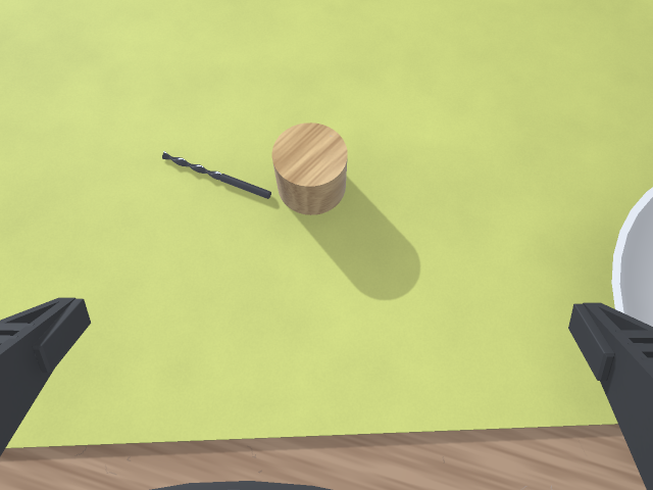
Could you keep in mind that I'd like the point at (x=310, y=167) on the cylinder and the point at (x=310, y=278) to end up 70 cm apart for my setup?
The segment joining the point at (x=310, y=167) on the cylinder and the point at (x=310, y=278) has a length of 4 cm.
